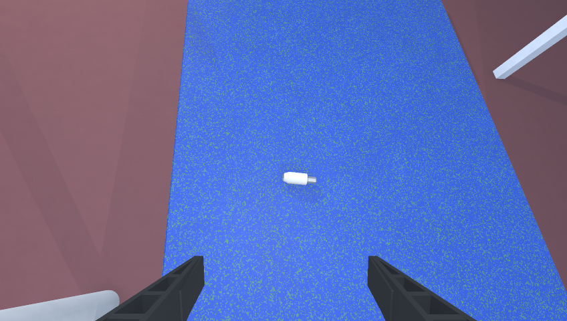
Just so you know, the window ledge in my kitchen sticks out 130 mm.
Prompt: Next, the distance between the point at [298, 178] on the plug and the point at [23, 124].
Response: 1337 mm

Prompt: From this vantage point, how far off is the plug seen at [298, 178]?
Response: 342 mm

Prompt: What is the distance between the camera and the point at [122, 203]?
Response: 1016 mm

